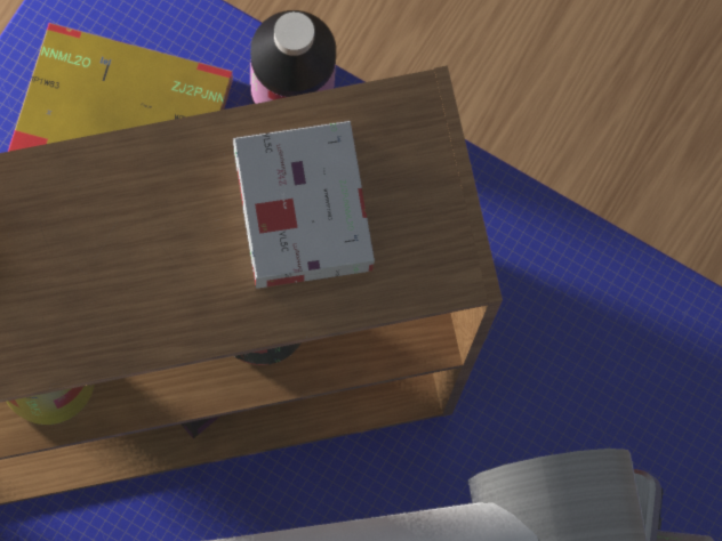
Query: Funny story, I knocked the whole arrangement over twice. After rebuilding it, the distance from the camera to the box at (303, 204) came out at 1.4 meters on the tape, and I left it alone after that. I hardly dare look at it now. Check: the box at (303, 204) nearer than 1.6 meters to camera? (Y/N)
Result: Y
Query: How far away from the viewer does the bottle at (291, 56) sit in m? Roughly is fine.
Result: Roughly 1.7 meters
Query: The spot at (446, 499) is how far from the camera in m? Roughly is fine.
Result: Roughly 1.8 meters
